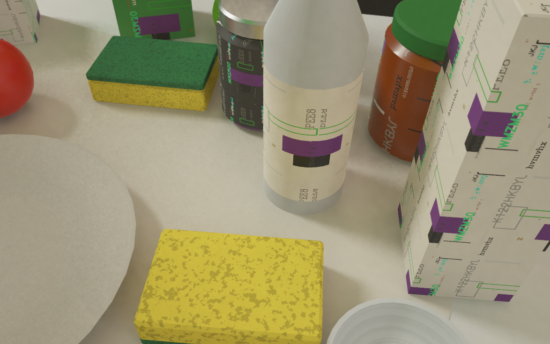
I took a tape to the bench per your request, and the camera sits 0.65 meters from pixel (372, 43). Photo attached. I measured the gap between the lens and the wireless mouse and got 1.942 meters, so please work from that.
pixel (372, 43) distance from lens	0.65 meters
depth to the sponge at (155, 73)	0.526 meters
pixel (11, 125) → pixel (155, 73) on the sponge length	0.16 meters
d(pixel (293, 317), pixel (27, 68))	0.384 meters
